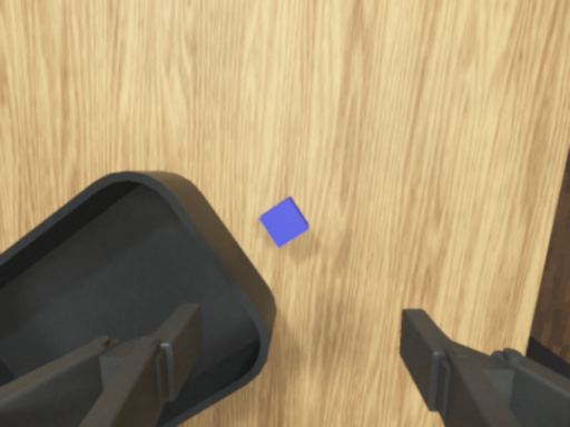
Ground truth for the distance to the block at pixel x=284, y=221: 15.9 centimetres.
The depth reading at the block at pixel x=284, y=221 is 15.9 centimetres.
